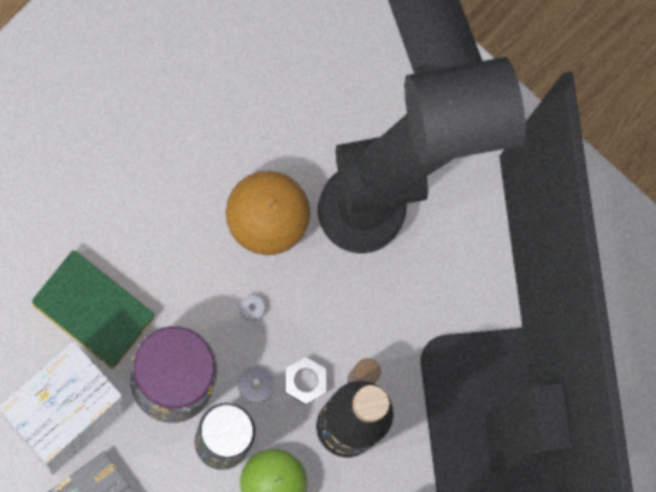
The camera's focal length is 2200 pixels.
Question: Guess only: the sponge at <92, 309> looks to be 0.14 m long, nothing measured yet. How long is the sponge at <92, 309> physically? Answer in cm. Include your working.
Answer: Distance from the camera ≈ 214.5 cm
Opposite edges: (51, 275), (135, 342)
Apparent size = √((135 - 51)² + (342 - 275)²) = 107 px
Real size = distance from the camera × apparent size / focal length = 214.5 × 107 / 2200 = 10.4 cm
